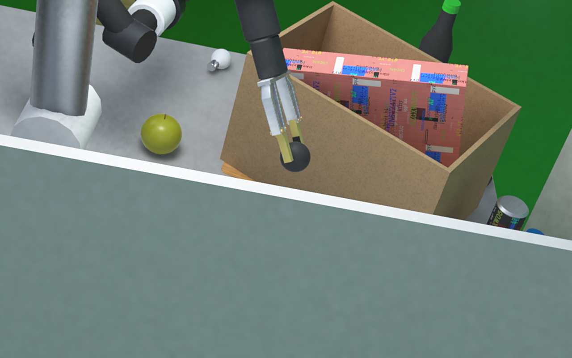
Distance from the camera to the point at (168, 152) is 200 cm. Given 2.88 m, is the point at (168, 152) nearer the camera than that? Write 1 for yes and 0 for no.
1
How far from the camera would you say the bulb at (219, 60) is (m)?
2.22
